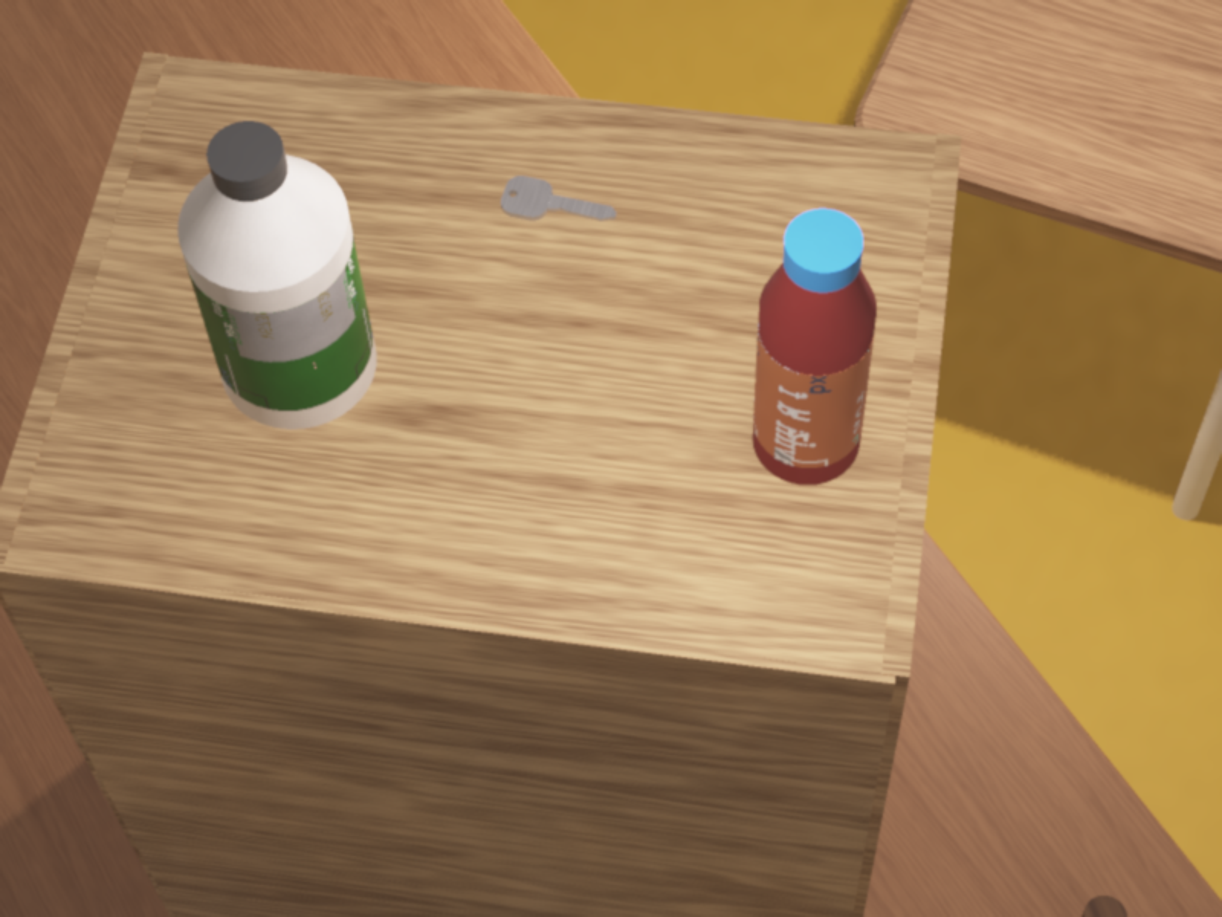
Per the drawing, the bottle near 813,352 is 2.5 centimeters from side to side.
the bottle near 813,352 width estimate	2.5 centimeters
